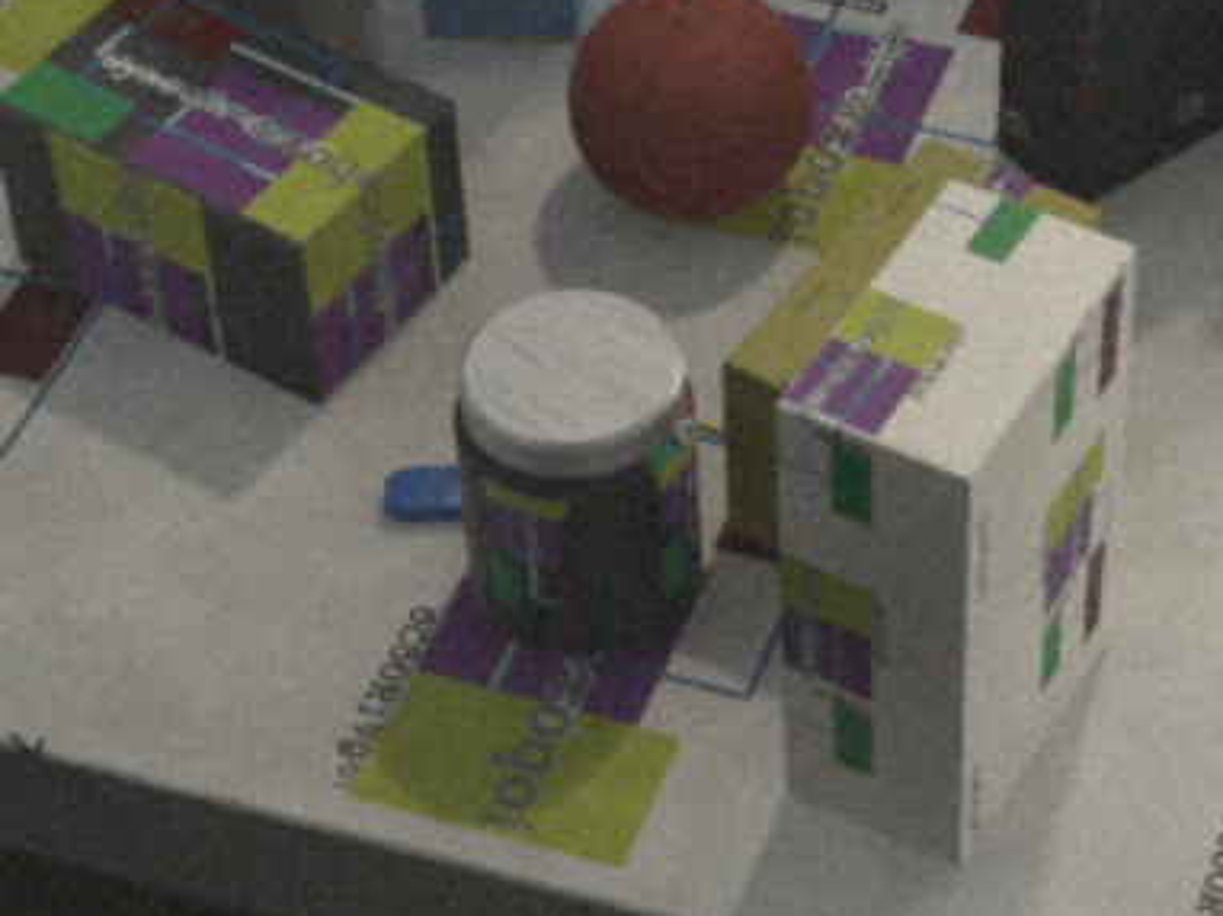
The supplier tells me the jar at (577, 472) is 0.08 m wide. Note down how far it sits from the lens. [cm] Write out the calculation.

Physical span = 8.0 cm, as given
Opposite edges: (463, 485), (695, 459)
Apparent span = sqrt((695 - 463)^2 + (485 - 459)^2) = 233 px
Focal length ≈ 3830 px
Depth = focal length * physical span / apparent span = 3830 * 8.0 / 233 = 131.5 cm
